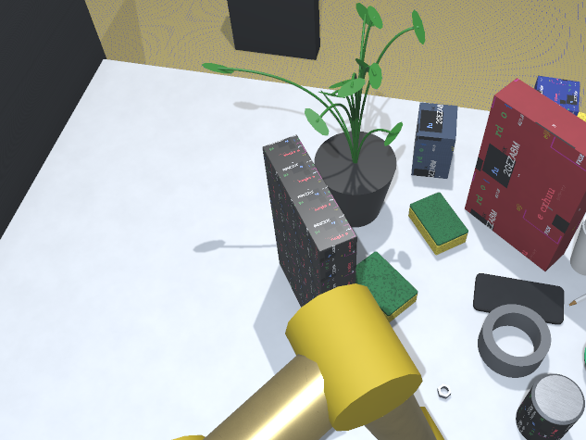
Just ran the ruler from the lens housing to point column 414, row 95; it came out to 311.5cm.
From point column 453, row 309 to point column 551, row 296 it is 20.9cm.
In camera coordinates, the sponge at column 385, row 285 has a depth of 138.4cm.
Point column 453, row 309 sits 138.9cm from the camera.
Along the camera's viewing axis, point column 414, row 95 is 311.5cm out.
